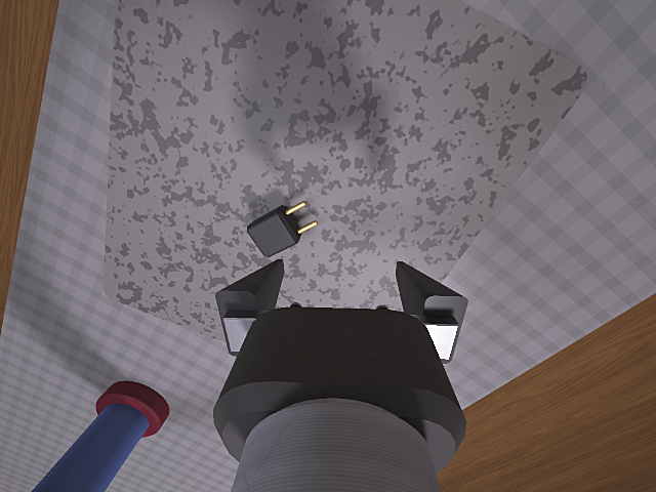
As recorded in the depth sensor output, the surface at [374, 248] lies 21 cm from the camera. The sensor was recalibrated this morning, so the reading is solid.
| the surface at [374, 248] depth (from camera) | 21 cm. |
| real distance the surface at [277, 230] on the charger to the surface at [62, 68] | 18.3 cm. |
